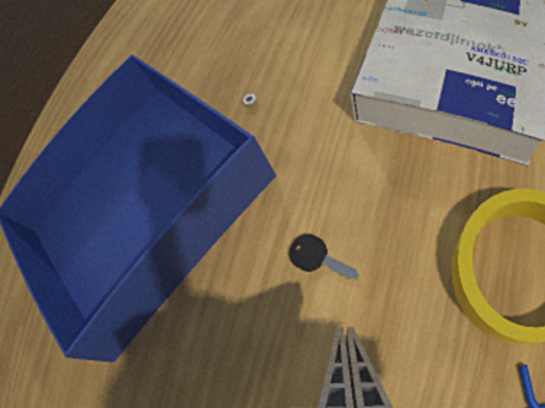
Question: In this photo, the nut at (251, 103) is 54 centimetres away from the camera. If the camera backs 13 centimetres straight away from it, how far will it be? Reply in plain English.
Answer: It works out to 67 centimetres.

